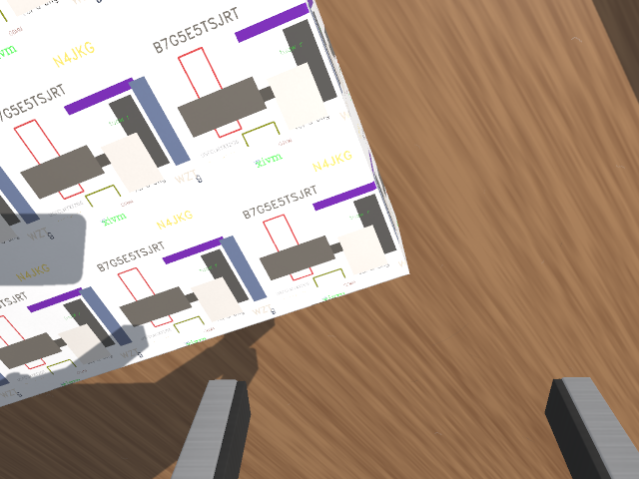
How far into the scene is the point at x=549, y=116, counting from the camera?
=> About 20.5 cm
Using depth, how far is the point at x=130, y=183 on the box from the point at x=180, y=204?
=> About 1.7 cm
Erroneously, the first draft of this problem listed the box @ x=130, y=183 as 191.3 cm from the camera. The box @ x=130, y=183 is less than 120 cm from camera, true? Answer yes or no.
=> Yes
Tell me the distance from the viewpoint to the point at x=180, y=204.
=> About 17.5 cm
